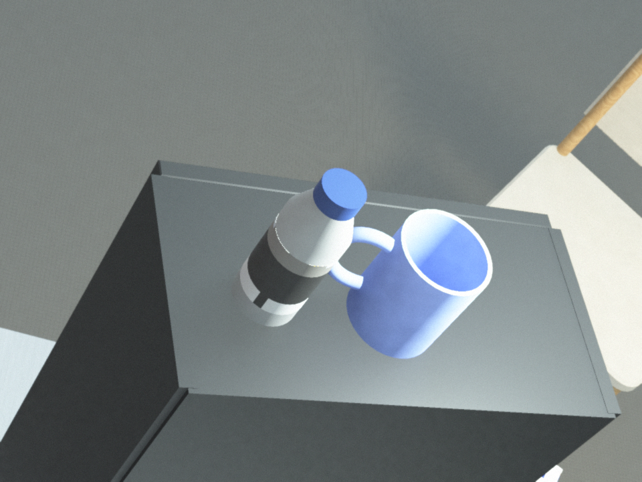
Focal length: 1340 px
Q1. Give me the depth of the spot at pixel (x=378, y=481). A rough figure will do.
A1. About 0.99 m

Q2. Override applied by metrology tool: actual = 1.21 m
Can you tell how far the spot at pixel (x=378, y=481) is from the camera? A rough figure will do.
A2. 1.21 m

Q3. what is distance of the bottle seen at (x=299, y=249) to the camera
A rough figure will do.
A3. About 1 m

